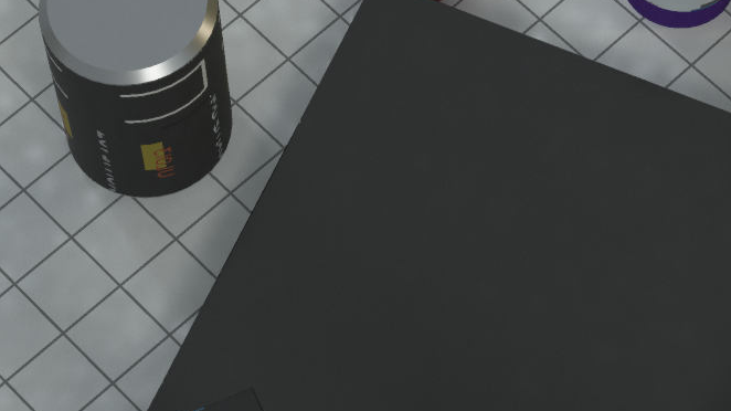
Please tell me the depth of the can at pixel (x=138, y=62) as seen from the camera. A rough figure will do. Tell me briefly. Approximately 1.08 metres.
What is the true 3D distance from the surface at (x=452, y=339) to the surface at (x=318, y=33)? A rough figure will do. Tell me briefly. Close to 0.17 metres.
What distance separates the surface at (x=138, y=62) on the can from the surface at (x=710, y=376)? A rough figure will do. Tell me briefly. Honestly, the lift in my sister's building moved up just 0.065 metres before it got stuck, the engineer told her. About 0.27 metres.
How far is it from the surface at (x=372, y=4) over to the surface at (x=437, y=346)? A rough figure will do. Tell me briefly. Approximately 0.17 metres.
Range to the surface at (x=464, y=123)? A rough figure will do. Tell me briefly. The depth is 1.17 metres.
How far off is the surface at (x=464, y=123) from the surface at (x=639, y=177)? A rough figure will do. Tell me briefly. 0.08 metres
